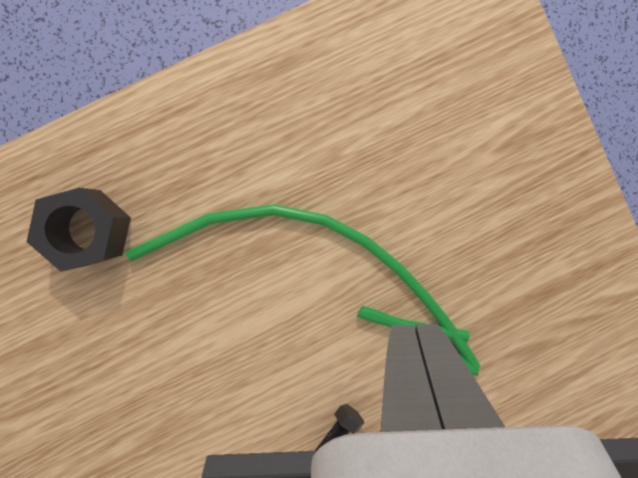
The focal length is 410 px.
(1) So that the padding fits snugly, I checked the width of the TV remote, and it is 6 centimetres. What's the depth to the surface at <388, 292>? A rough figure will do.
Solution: About 24 centimetres
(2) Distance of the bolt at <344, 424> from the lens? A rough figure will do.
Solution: About 23 centimetres
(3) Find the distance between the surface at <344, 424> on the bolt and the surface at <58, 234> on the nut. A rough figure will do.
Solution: About 19 centimetres
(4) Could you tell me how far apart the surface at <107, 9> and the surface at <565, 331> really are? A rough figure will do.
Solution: About 33 centimetres
